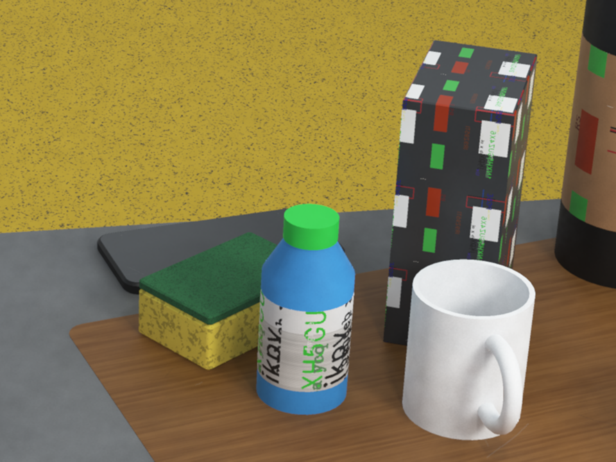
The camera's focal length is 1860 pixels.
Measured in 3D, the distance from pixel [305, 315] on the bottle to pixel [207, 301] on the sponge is 8.4cm.
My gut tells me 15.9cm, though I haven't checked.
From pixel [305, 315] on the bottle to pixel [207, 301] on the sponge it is 8.4cm.
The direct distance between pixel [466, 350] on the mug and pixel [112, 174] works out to 251.9cm.
